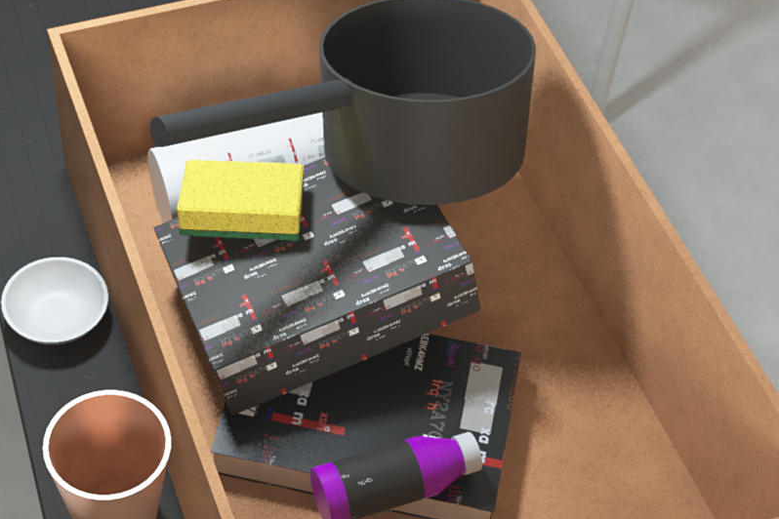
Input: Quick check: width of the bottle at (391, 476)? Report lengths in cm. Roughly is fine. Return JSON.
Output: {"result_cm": 4}
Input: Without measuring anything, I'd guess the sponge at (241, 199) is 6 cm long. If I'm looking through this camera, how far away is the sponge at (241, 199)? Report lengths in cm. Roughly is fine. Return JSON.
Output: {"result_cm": 123}
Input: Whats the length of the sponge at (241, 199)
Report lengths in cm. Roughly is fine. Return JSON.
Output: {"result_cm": 10}
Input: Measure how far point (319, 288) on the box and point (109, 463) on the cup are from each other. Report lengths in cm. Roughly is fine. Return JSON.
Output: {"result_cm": 21}
